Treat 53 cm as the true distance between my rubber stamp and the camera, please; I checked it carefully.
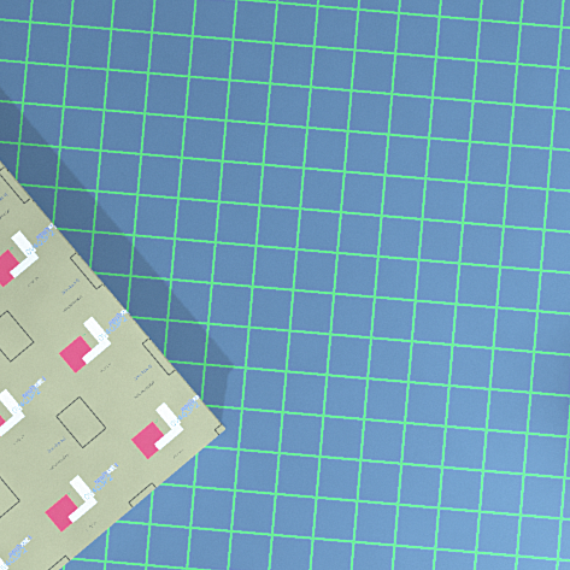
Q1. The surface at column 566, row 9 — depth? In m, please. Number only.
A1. 1.72

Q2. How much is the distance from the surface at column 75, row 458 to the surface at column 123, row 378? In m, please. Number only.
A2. 0.04

